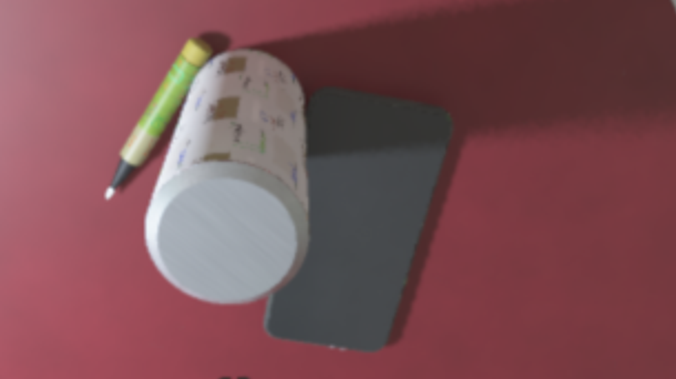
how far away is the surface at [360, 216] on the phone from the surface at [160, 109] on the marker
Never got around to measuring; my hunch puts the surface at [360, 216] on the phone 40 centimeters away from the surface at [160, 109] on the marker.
approximately 11 centimeters
